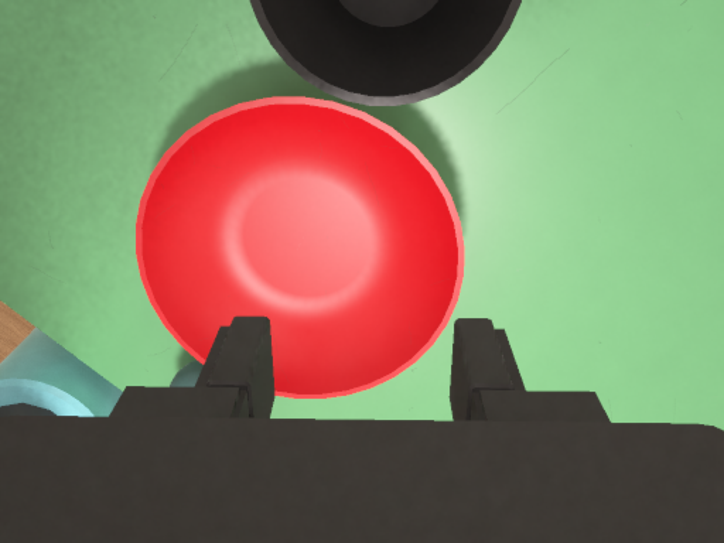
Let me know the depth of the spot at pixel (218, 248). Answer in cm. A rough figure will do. The depth of the spot at pixel (218, 248) is 34 centimeters.
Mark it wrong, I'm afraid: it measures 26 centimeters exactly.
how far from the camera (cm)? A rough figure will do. Relative to the camera, the spot at pixel (218, 248) sits at a depth of 26 centimeters.
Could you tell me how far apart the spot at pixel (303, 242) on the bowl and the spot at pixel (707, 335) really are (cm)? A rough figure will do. The spot at pixel (303, 242) on the bowl and the spot at pixel (707, 335) are 17 centimeters apart.
